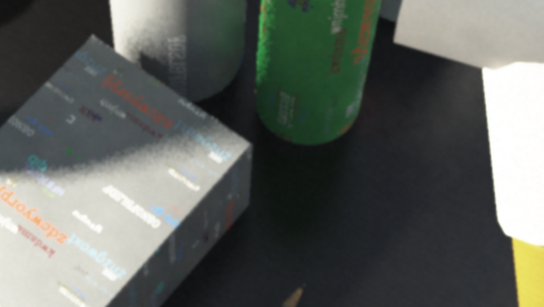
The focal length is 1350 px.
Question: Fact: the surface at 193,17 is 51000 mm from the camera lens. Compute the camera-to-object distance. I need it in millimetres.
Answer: 51000 mm can't be right. It looks like about 619 mm.

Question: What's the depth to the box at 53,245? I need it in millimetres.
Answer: approx. 579 mm

